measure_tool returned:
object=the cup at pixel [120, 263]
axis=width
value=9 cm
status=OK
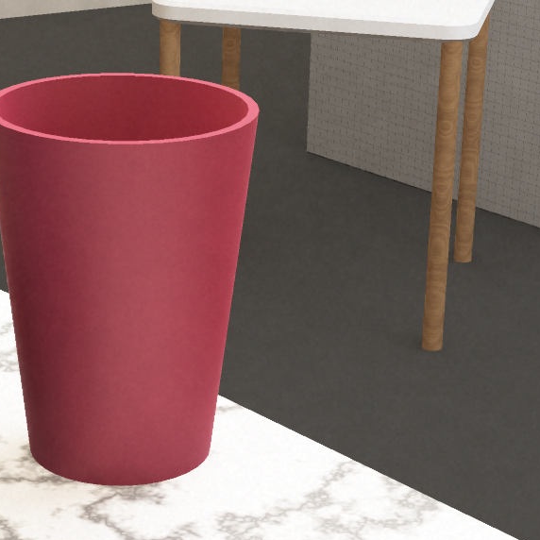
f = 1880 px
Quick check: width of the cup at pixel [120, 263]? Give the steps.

True size ≈ 9.0 cm (your figure)
So the width is 9.0 cm.
